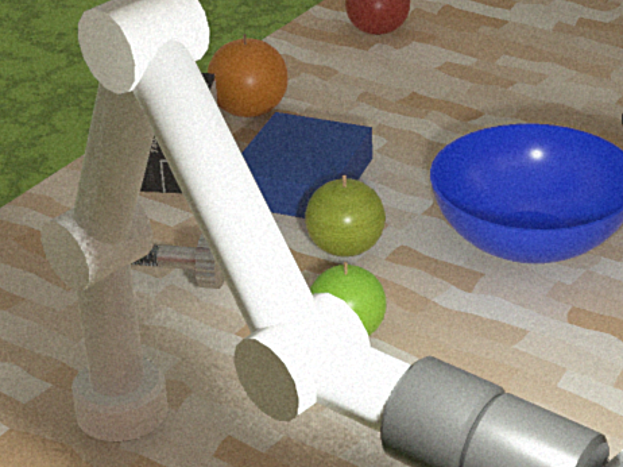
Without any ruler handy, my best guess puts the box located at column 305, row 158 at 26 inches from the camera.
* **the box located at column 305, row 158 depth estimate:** 53 inches
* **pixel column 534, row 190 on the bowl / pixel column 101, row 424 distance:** 19 inches
